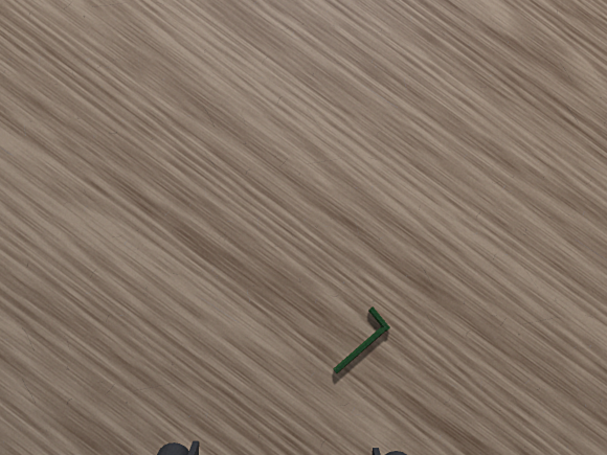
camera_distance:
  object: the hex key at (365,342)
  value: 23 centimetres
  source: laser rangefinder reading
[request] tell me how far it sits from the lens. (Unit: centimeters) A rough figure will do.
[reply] 23
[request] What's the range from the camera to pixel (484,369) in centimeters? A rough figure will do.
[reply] 23
